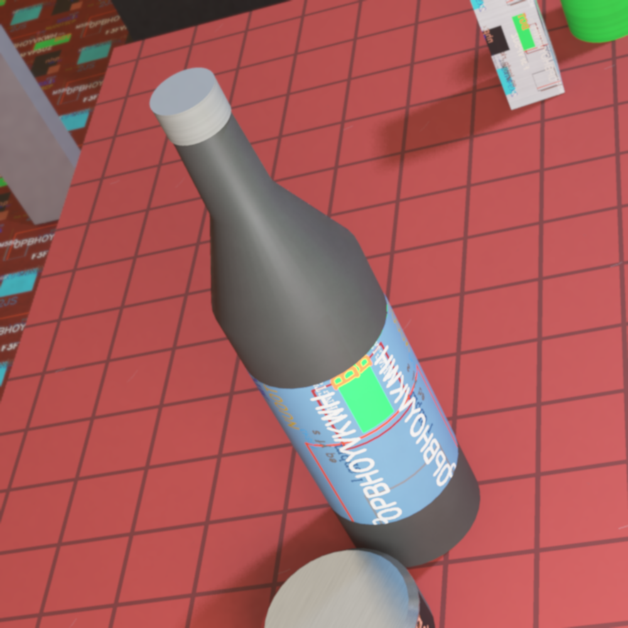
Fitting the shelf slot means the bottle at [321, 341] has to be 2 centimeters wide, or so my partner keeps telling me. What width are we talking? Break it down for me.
Depth ≈ 72.9 cm
Opposite edges: (235, 351), (376, 280)
Size in the image = sqrt((376 - 235)^2 + (351 - 280)^2) = 158 px
Focal length ≈ 1560 px
True size = depth * size in the image / focal length = 72.9 * 158 / 1560 = 7.4 cm
